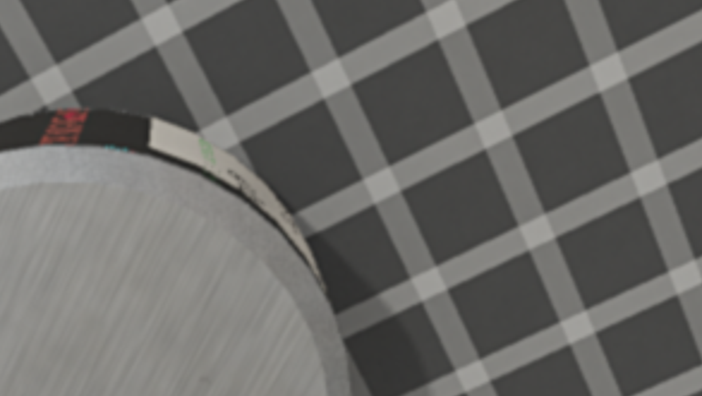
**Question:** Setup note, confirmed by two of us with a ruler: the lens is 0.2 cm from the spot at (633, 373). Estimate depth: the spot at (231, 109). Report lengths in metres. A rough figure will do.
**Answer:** 0.17 m

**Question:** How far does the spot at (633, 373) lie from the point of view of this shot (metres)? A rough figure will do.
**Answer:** Roughly 0.2 m. The 0.2 cm figure must have the wrong number or unit.

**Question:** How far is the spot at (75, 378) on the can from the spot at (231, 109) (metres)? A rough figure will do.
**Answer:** 0.05 m

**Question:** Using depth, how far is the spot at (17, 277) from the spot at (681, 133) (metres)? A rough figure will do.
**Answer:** 0.12 m

